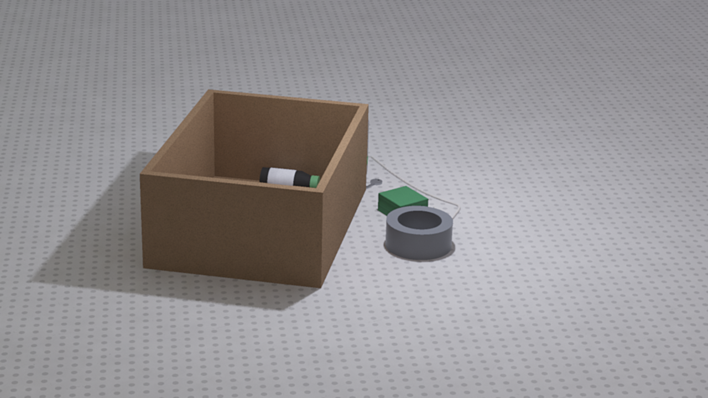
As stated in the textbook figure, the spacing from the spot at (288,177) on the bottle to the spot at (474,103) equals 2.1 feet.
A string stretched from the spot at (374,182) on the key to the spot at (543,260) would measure 1.4 feet.
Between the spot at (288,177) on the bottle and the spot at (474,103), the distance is 2.1 feet.
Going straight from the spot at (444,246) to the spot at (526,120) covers 2.2 feet.
